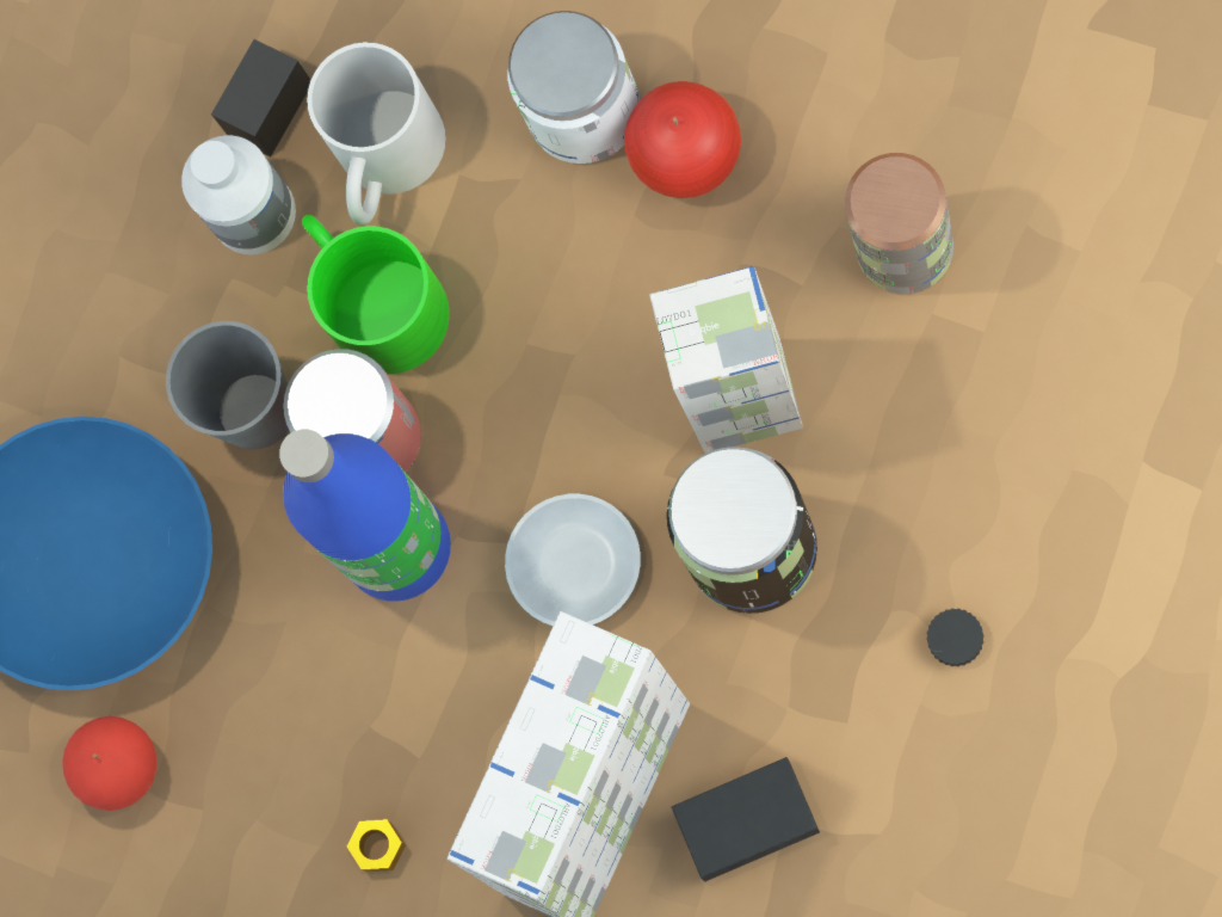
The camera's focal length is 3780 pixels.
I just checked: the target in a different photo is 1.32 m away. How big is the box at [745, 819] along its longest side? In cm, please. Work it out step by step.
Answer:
Distance ~ 248.1 cm
Edge pixels: (686, 844), (803, 794)
Size in the image = sqrt((803 - 686)**2 + (844 - 794)**2) = 127 px
Real size = distance * size in the image / focal length = 248.1 * 127 / 3780 = 8.3 cm
